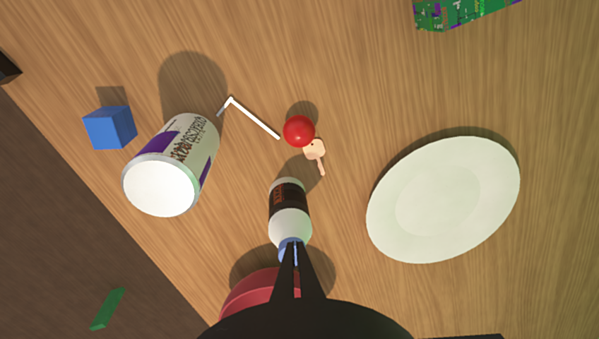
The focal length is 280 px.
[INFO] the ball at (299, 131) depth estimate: 12.6 inches
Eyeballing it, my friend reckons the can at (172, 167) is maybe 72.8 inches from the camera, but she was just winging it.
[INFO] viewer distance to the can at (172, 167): 9.3 inches
